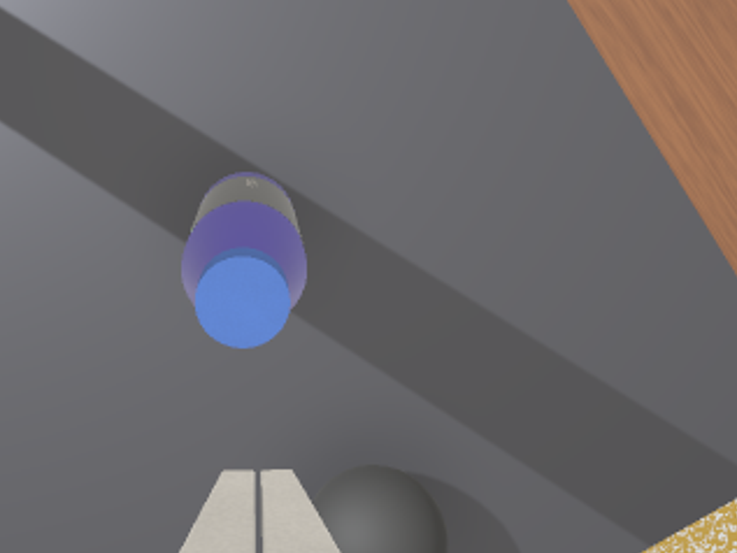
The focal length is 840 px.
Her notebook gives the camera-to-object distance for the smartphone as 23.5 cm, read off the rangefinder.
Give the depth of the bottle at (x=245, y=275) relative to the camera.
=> 26 cm
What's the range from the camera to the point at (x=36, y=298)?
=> 39.4 cm
